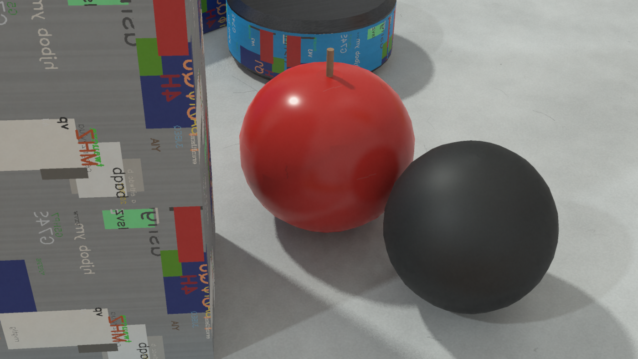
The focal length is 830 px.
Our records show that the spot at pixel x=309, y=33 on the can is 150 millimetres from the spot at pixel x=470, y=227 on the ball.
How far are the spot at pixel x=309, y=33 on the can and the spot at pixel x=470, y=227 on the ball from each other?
From what you told me, 150 millimetres.

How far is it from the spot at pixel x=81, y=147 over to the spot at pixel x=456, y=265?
It comes to 103 millimetres.

